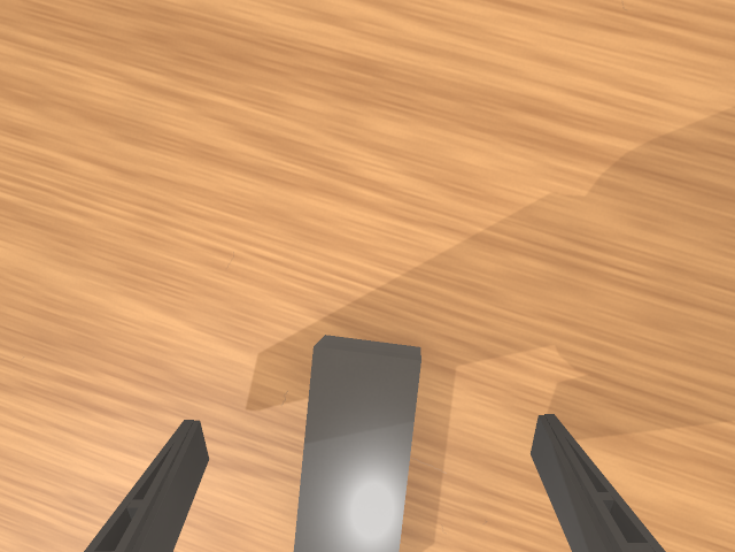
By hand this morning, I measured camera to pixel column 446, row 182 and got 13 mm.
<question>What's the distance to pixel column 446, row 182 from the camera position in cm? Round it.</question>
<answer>It looks closer to 13 cm, so I'd double-check that 13 mm.</answer>
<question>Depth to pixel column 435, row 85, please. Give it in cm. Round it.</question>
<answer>12 cm</answer>
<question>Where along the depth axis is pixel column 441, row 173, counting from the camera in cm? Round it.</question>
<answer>13 cm</answer>
